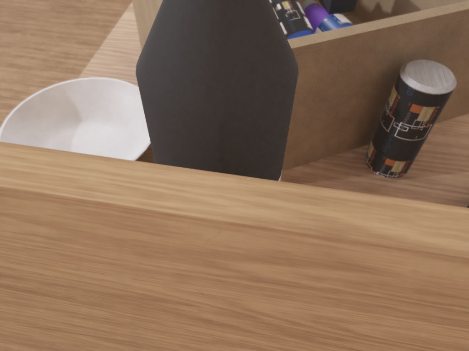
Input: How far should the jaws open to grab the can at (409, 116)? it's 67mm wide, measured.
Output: 67mm
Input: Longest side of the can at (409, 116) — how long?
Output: approx. 177mm
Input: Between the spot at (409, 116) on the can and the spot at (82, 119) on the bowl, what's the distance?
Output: approx. 514mm
